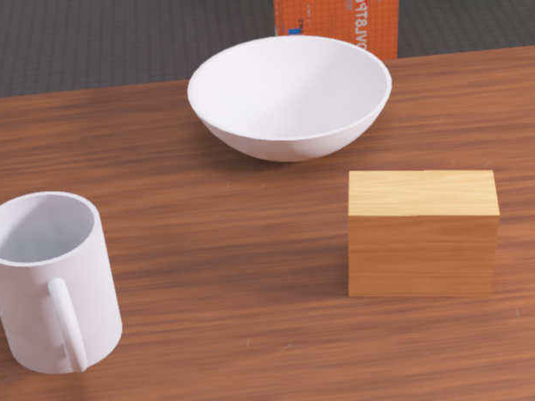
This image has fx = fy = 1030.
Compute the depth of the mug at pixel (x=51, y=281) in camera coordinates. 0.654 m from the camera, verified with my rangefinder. 0.654 m
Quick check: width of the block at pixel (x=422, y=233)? 0.101 m
